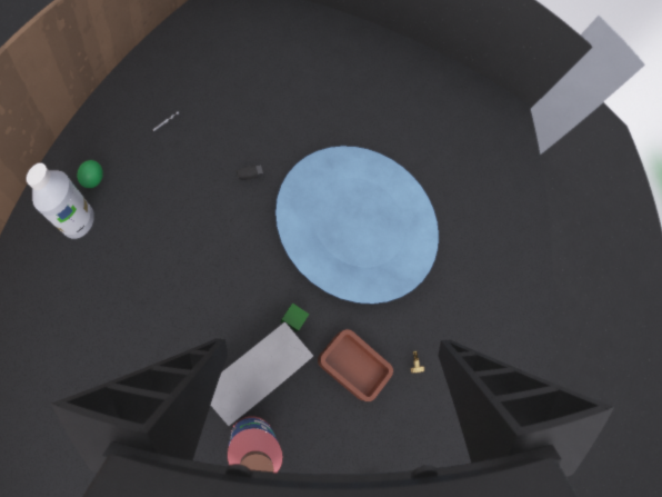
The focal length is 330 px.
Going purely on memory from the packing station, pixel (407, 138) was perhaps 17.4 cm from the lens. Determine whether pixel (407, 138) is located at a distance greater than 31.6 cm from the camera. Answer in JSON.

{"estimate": true}

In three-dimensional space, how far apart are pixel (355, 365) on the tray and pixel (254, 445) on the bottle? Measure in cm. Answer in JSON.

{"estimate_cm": 19.8}

